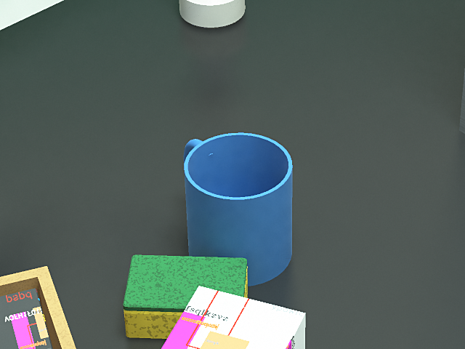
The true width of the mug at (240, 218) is 8.6 centimeters.
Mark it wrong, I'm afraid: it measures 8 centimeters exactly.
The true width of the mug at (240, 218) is 8 centimeters.
